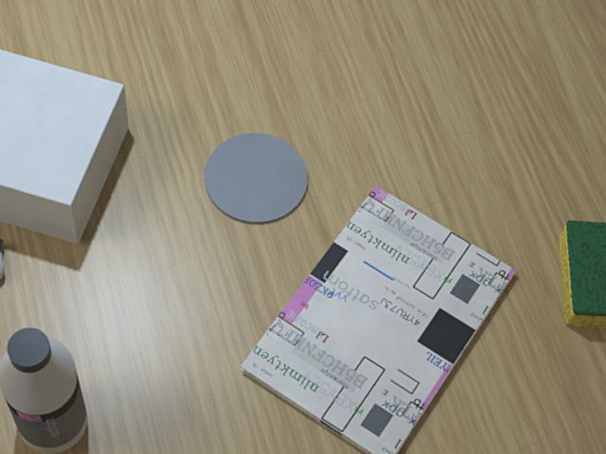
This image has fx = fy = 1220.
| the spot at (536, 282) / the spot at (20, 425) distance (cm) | 47 |
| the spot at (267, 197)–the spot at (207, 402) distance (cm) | 20.4 |
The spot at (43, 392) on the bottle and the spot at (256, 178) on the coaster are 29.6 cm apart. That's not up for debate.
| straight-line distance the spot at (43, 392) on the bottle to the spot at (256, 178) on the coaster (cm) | 29.6 |
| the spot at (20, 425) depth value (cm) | 86.8 |
